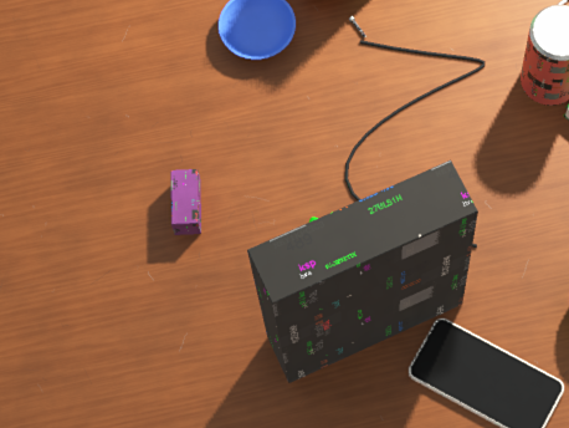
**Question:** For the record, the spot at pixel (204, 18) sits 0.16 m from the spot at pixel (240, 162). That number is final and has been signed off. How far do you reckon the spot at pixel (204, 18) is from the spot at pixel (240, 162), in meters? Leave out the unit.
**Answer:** 0.16

